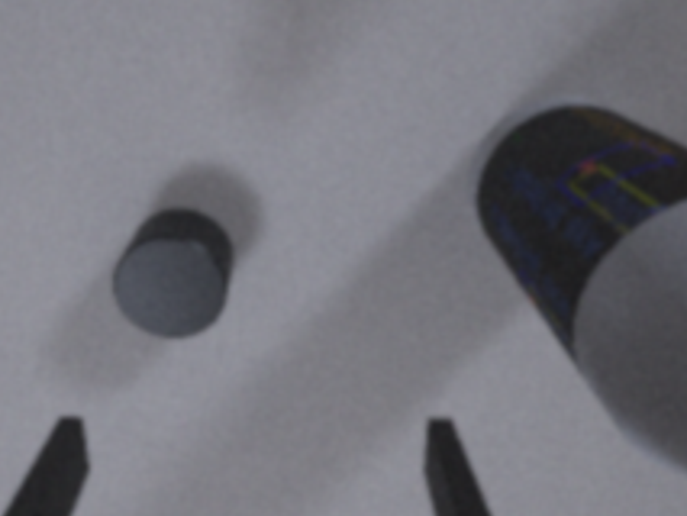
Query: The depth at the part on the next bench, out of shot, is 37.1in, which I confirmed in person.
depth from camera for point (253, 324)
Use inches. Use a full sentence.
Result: Measured from the camera, point (253, 324) is 11.2in away.
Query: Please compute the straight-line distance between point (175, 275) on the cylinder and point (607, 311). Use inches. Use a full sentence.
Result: The distance from point (175, 275) on the cylinder to point (607, 311) is 5.8in.
